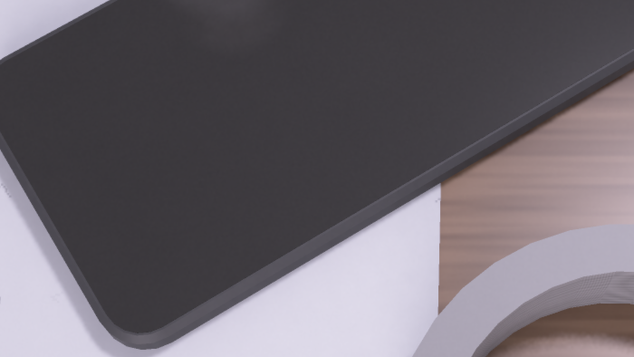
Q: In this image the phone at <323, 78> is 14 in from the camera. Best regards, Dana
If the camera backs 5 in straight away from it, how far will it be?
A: 19 in
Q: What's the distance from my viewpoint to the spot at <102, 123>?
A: 14 in
